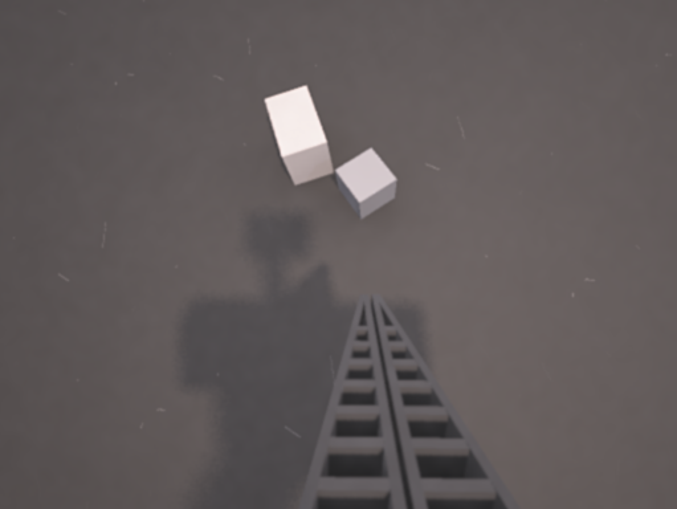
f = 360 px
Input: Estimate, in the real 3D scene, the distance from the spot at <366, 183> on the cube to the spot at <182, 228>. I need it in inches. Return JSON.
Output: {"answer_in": 6}
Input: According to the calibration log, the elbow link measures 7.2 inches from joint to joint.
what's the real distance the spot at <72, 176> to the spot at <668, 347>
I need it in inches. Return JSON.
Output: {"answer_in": 18.5}
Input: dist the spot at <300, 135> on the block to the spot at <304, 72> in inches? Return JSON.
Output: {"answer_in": 4.4}
